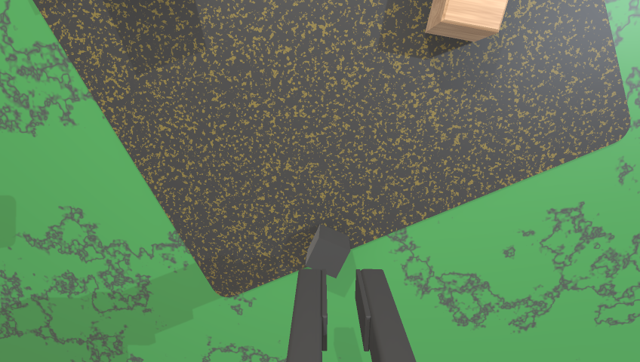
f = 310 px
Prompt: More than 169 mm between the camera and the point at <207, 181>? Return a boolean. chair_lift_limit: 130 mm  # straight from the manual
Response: True

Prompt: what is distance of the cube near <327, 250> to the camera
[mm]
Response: 200 mm.

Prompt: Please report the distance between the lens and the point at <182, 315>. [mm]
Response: 245 mm.

